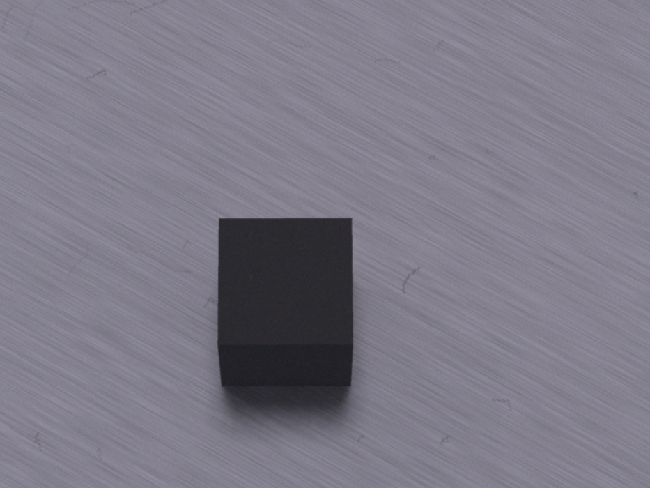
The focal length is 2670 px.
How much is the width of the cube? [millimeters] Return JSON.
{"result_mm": 35}
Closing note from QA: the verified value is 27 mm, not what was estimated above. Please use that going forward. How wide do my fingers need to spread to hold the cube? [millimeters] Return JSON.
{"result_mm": 27}
